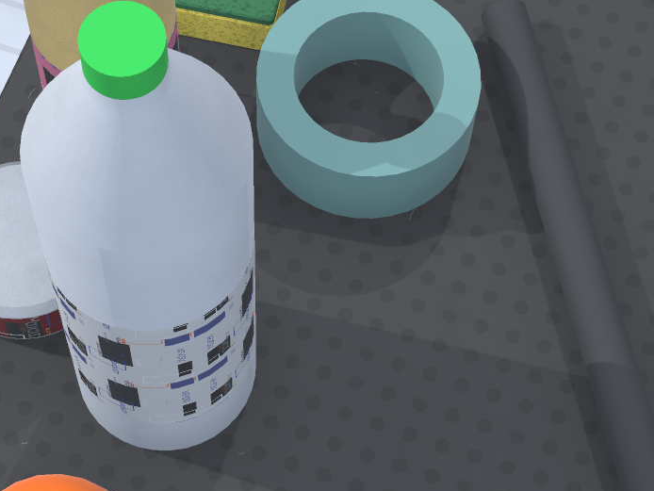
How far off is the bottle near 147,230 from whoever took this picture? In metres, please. Approximately 0.656 meters.
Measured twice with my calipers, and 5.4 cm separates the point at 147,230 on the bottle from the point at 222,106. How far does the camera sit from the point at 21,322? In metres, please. 0.868 meters.
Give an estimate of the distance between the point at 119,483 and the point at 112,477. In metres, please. 0.005 meters
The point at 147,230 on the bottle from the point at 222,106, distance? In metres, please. It's 0.054 meters.
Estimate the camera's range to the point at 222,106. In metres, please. That's 0.664 meters.
